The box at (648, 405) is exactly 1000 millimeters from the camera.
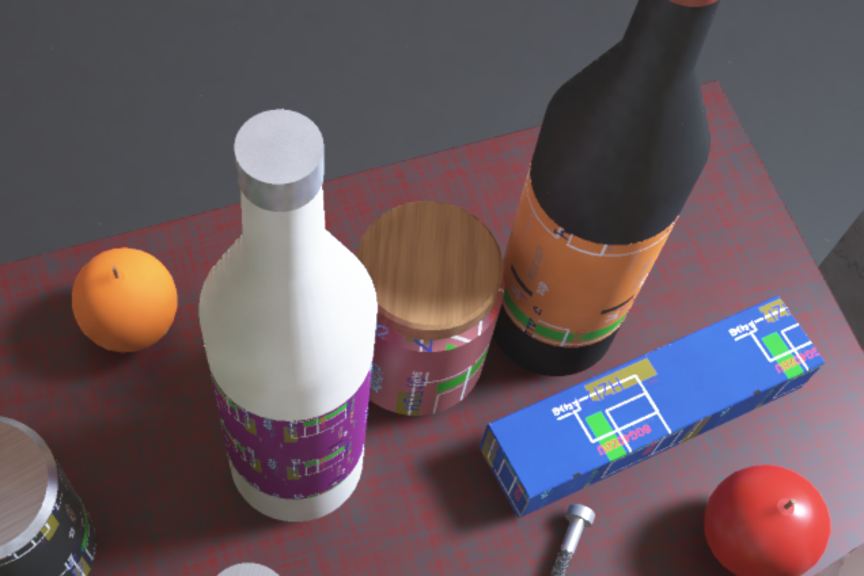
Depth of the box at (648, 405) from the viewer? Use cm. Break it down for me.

Distance ≈ 100.0 cm (as stated)
So the depth is 100.0 cm.
